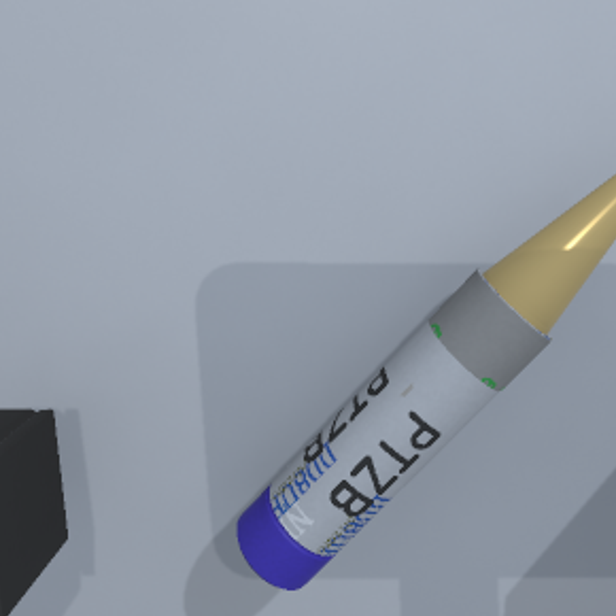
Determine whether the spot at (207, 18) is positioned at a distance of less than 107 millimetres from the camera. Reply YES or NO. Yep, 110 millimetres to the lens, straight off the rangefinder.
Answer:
NO.
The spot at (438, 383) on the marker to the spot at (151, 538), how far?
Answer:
Roughly 68 millimetres.
